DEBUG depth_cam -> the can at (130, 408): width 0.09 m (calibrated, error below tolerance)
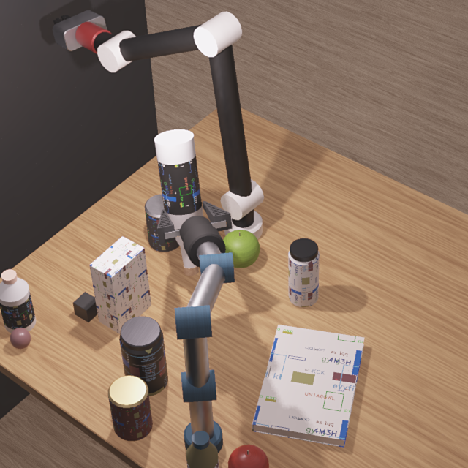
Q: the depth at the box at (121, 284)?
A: Depth: 2.9 m.
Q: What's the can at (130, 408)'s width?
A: It's 0.09 m, as stated.
